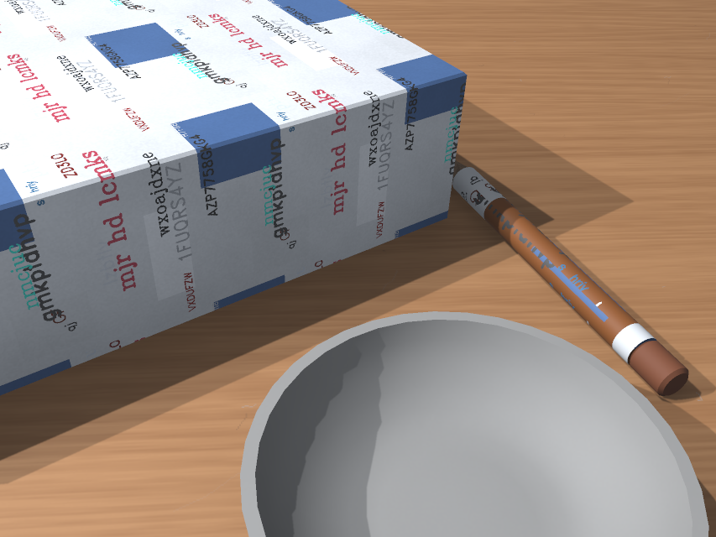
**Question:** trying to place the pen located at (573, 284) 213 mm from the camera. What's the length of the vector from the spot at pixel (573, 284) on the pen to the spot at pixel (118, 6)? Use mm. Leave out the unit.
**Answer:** 178

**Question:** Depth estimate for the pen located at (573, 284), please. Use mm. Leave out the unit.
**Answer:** 224

